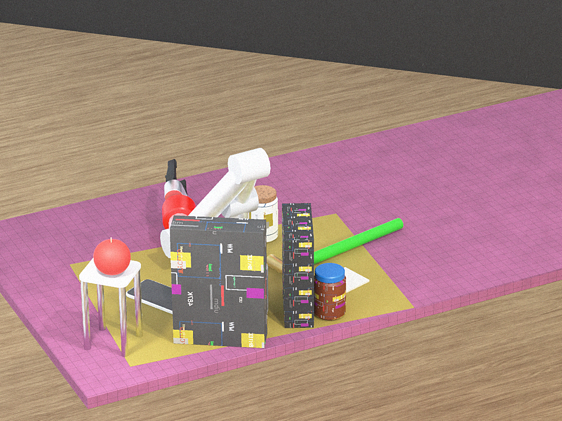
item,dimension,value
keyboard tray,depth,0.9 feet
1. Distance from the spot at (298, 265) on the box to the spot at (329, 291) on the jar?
0.3 feet
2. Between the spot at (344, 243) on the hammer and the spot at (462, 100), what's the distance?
9 feet
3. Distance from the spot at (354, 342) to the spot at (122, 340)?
5.9 feet
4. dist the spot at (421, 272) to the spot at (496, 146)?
2.1 feet
